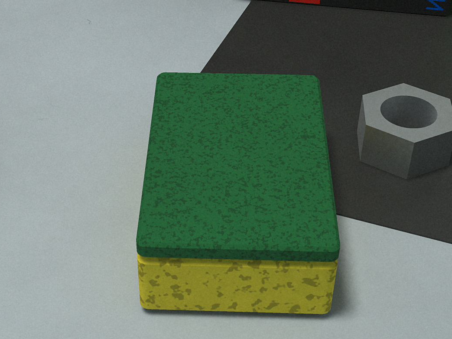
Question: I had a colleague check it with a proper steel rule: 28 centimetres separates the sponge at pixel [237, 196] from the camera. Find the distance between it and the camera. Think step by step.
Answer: Depth ≈ 28.0 cm (your figure)
No estimate is needed, so the answer is 28.0 cm.
